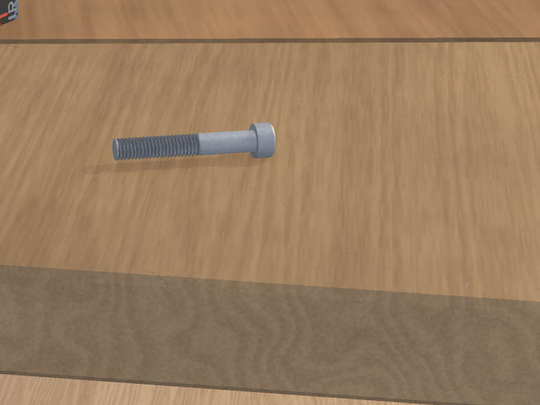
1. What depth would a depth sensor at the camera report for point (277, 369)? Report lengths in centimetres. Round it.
46 centimetres.
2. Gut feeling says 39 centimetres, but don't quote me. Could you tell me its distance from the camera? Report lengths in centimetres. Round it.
46 centimetres.
